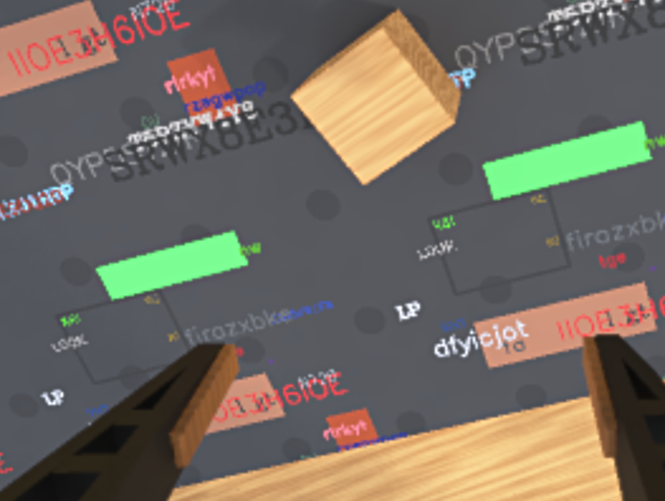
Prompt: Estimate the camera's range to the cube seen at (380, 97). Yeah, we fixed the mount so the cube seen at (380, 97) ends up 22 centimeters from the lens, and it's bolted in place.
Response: 22 centimeters.

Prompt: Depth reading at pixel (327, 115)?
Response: 22.6 centimeters.

